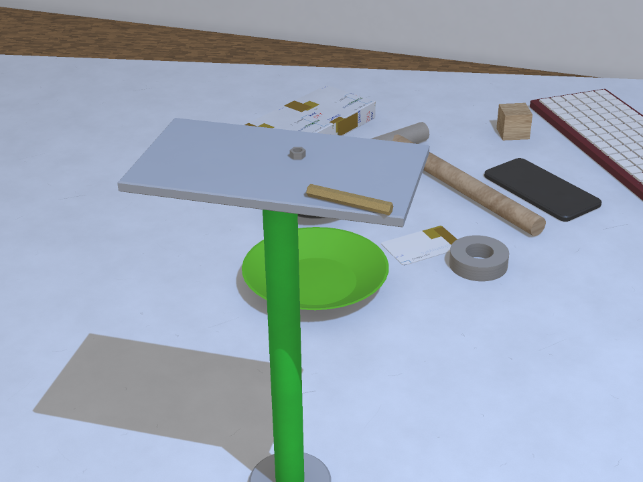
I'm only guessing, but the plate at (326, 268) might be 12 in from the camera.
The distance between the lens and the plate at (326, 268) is 43 in.
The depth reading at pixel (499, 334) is 40 in.
